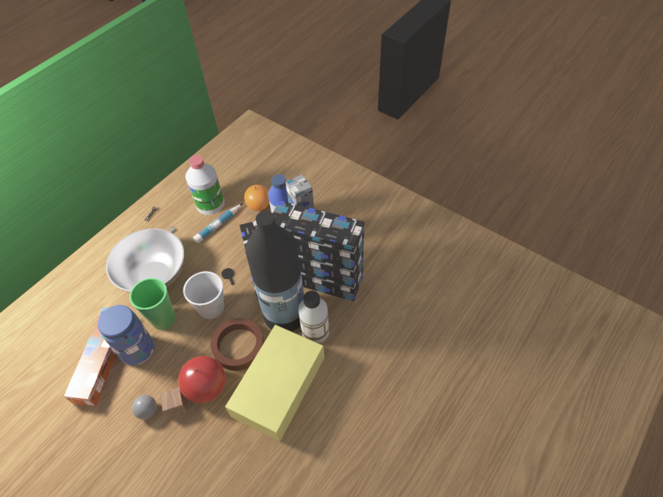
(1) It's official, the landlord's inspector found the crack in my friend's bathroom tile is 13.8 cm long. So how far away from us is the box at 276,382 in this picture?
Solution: About 95.2 cm
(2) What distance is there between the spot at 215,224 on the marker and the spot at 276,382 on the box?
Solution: About 42.8 cm
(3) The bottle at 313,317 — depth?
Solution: About 97.5 cm
